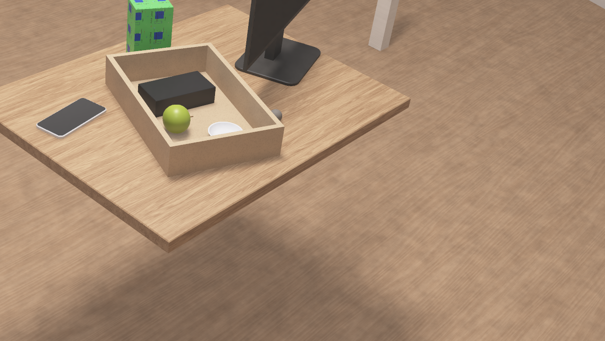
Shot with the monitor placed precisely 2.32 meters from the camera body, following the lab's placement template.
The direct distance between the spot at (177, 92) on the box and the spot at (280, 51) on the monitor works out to 0.42 meters.
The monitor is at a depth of 2.32 meters.
